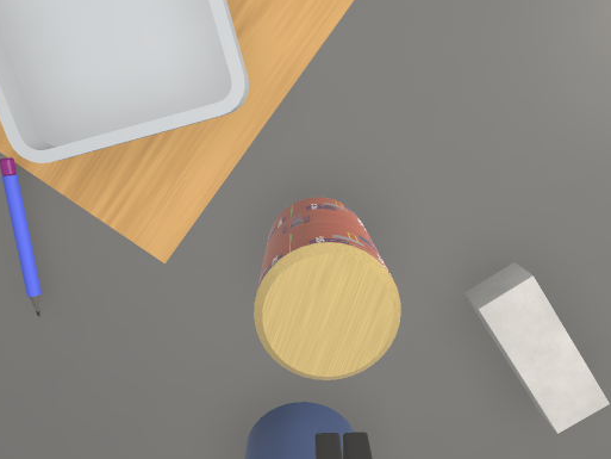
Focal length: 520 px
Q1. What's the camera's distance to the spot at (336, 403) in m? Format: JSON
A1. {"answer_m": 0.376}

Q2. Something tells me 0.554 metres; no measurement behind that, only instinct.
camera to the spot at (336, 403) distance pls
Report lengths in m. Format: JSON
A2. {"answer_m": 0.376}

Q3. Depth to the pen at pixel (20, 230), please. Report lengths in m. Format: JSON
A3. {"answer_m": 0.334}

